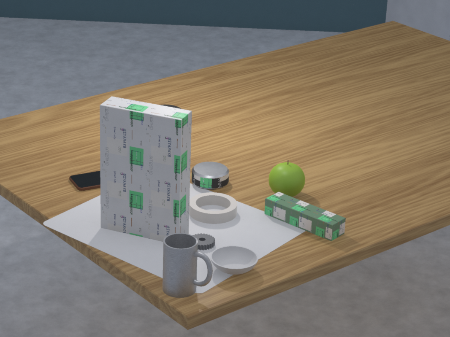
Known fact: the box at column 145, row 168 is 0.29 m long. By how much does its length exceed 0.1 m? 0.19 m
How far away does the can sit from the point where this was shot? 2.76 m
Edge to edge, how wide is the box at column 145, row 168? 0.19 m
